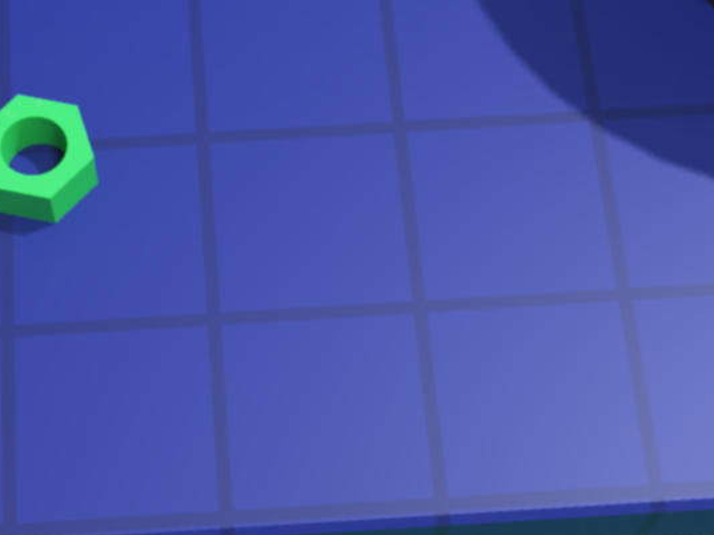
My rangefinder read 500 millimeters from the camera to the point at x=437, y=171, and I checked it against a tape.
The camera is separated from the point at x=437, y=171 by 500 millimeters.
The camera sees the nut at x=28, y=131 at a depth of 489 millimeters.
